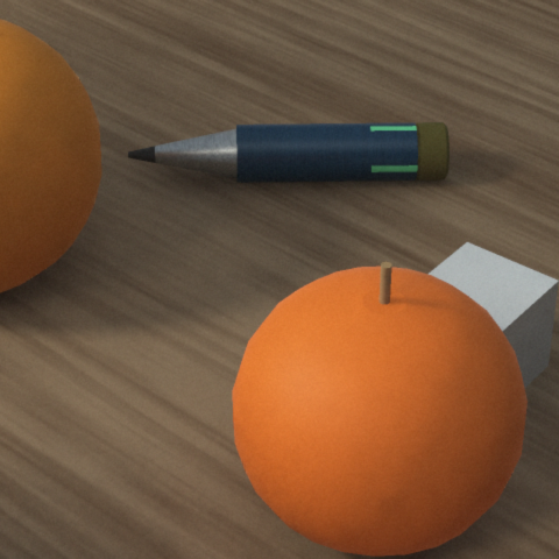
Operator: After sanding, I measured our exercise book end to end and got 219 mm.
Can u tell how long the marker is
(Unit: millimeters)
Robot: 100
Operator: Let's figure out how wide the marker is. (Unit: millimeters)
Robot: 18
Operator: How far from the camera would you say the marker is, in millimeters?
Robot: 541
